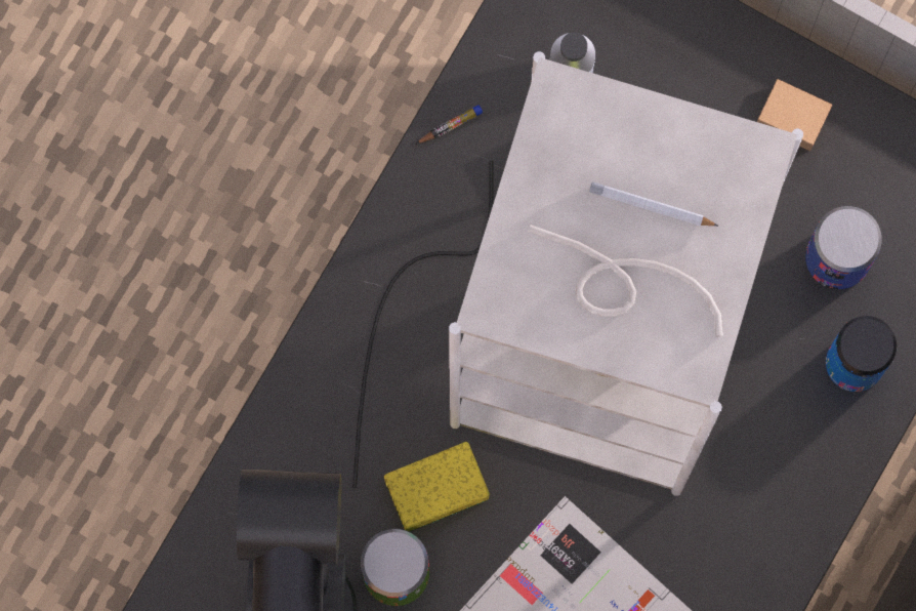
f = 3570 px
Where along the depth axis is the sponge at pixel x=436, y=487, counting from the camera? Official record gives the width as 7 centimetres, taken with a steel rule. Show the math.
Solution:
True span = 7.0 cm (your figure)
Opposite edges: (425, 459), (448, 516)
Span in the image = √((448 - 425)² + (516 - 459)²) = 61 px
Depth = focal length × true span / span in the image = 3570 × 7.0 / 61 = 409.7 cm
